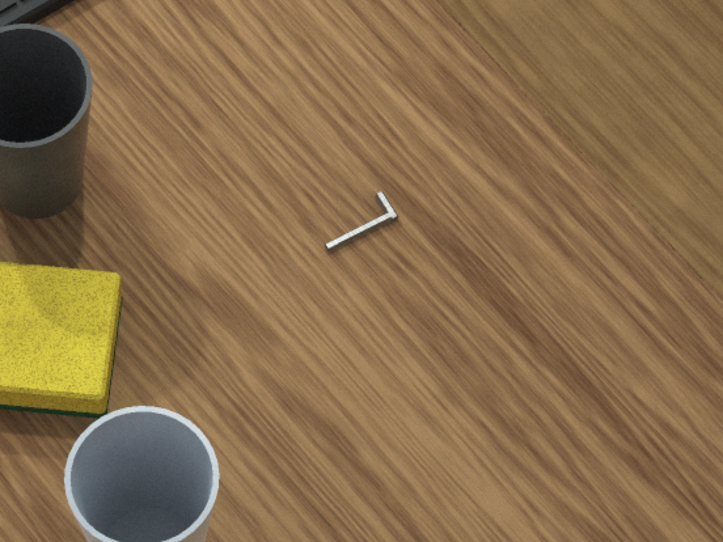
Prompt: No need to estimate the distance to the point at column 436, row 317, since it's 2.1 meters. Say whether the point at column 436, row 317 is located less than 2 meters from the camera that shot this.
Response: no

